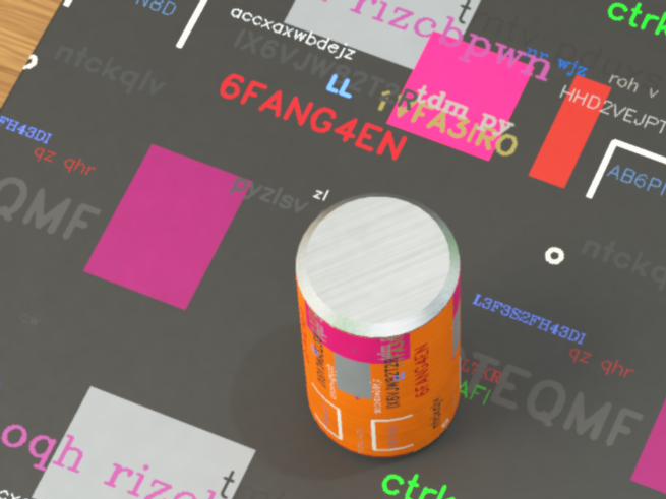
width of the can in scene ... 6 cm
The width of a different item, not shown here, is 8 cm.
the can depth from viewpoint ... 129 cm
